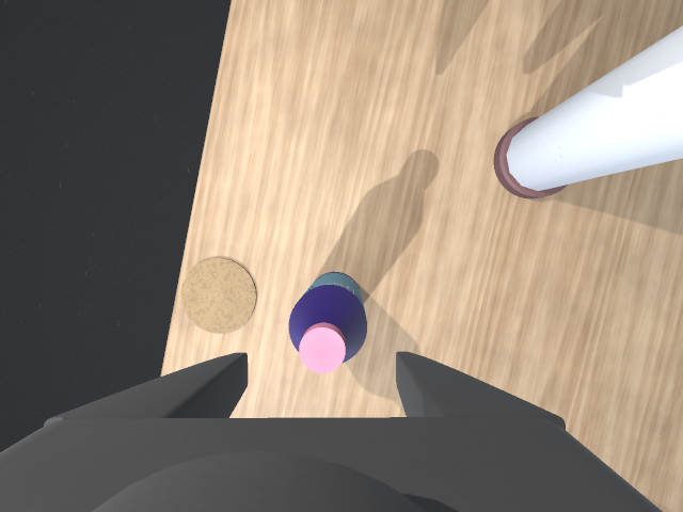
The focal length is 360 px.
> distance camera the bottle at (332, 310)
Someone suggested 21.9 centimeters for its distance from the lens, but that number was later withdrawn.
About 26.4 centimeters.
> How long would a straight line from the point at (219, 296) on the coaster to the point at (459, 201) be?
Just about 31 centimeters.
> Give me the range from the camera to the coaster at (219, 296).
Maybe 43.2 centimeters.
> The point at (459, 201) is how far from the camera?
42.4 centimeters.
